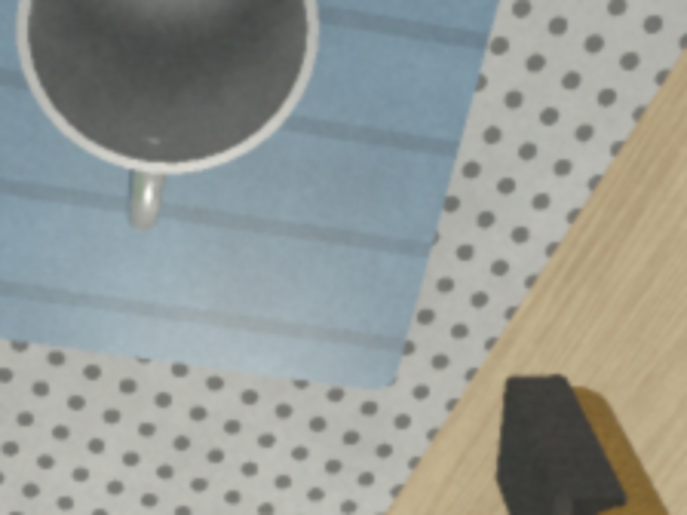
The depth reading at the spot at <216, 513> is 53.5 cm.
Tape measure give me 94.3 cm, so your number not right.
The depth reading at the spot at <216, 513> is 94.3 cm.
